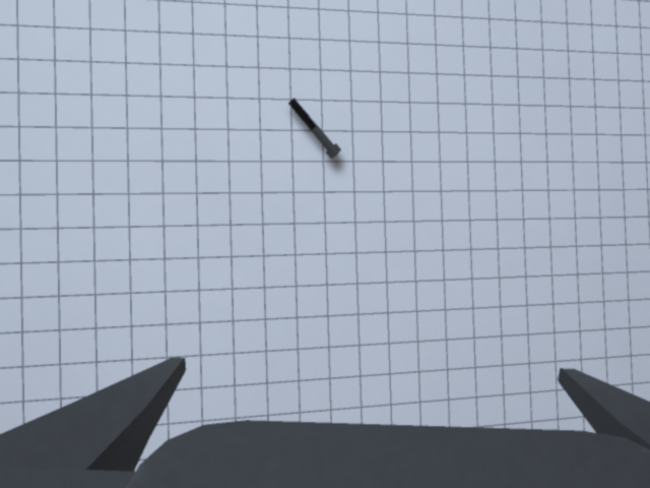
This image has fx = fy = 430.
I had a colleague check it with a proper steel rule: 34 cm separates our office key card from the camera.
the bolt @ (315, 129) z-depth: 23 cm.
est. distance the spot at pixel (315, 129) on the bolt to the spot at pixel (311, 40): 5 cm.
